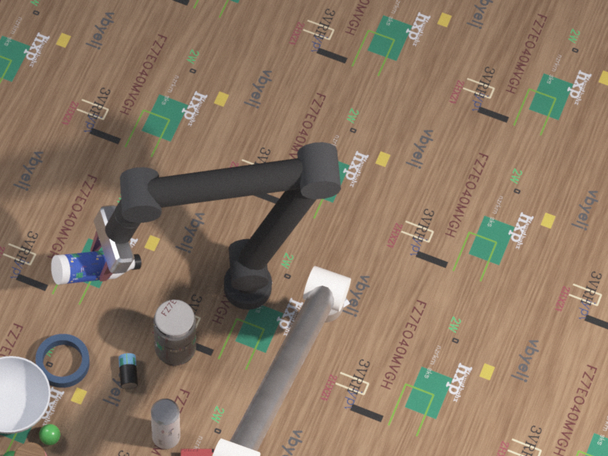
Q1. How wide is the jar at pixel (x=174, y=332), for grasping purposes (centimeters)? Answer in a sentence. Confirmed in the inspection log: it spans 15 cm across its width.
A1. Measured across, the jar at pixel (x=174, y=332) comes to 15 cm.

